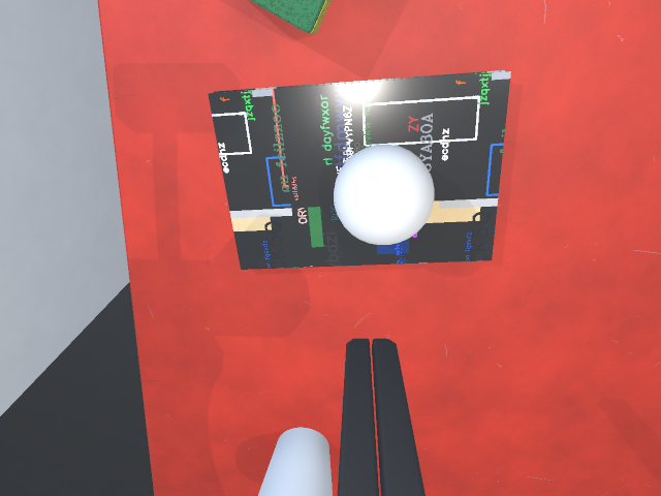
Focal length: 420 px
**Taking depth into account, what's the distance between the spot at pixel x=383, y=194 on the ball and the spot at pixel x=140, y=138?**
7 inches

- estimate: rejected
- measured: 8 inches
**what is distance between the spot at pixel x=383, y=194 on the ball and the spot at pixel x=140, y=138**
8 inches

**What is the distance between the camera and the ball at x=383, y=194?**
10.1 inches

